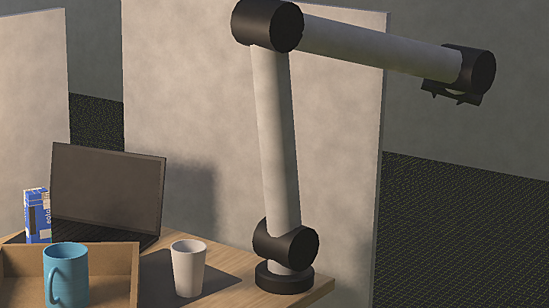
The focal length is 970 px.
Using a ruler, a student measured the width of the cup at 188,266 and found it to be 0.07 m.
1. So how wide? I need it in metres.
0.07 m
